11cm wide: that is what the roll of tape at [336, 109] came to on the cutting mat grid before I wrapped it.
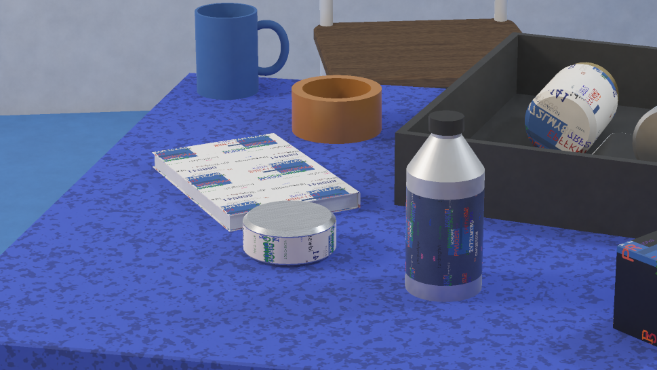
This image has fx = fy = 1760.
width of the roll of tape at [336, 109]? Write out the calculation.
Actual size ~ 11.0 cm (from the question)
There's nothing to calculate: the width is 11.0 cm.
